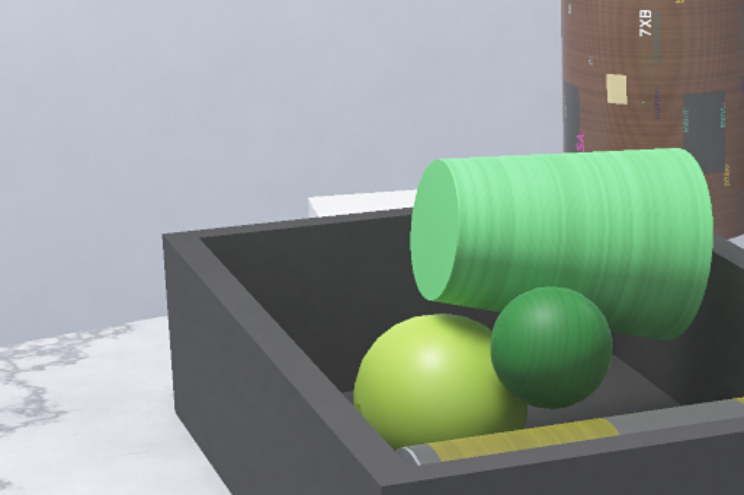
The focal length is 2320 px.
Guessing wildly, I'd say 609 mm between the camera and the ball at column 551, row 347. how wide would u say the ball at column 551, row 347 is 42 mm
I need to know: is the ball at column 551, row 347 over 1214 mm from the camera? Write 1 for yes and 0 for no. 0
